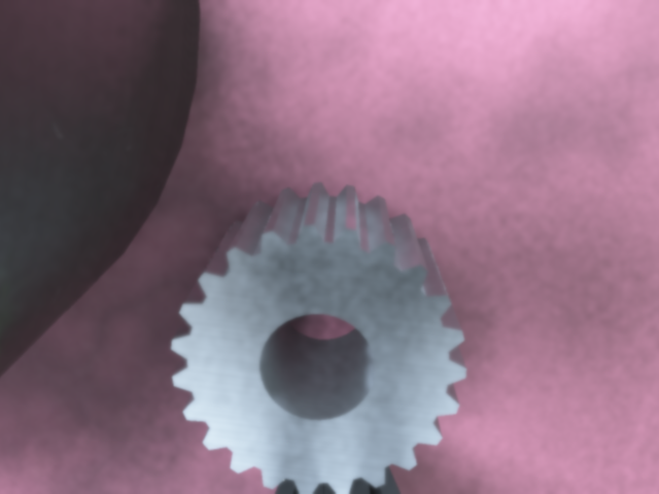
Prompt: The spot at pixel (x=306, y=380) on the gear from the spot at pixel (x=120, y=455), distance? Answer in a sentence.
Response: I get 3.4 cm.

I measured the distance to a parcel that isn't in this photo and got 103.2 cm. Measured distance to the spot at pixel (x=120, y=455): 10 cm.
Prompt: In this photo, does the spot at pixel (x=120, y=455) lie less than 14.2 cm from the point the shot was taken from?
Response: Yes.

